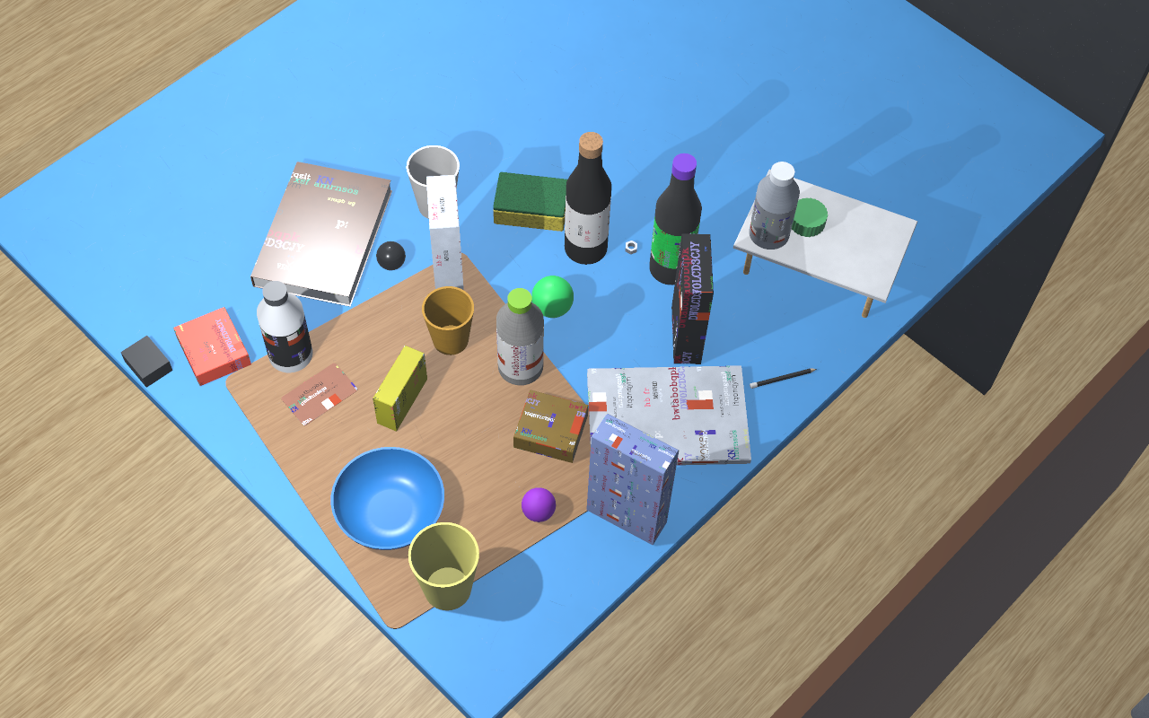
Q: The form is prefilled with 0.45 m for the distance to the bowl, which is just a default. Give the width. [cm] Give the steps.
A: Depth: about 194.1 cm
Opposite edges: (344, 532), (429, 461)
Size in the image = sqrt((429 - 344)^2 + (532 - 461)^2) = 111 px
Focal length: about 1570 px
Real size = depth * size in the image / focal length = 194.1 * 111 / 1570 = 13.7 cm
